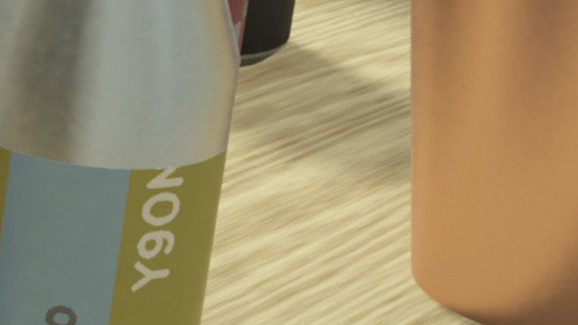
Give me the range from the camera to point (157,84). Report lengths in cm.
44
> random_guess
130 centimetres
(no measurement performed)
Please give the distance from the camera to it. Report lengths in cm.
44
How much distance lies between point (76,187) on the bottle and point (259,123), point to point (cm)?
28
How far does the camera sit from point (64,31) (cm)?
43
